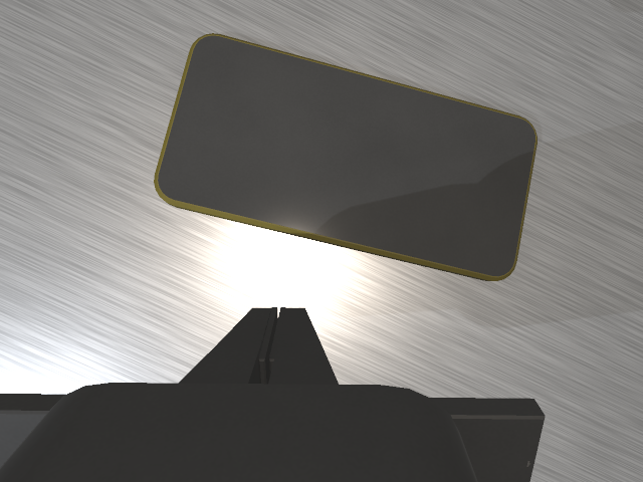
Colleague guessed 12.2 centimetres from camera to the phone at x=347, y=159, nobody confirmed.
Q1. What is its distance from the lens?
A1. About 17.1 centimetres.

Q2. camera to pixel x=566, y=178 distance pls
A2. About 18.9 centimetres from the camera.

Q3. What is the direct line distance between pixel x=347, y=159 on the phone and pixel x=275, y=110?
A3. They're about 3.5 centimetres apart.

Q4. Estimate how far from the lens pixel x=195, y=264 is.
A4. 16.8 centimetres from the camera.

